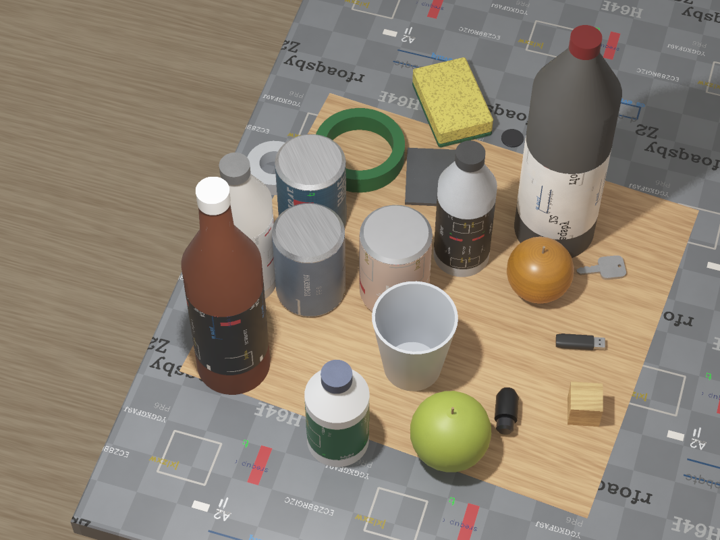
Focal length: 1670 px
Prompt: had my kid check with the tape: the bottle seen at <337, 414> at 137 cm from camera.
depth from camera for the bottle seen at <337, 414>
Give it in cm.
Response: 137 cm

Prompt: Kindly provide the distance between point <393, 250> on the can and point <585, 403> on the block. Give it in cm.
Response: about 21 cm

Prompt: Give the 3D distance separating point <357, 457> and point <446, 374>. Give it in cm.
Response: about 12 cm

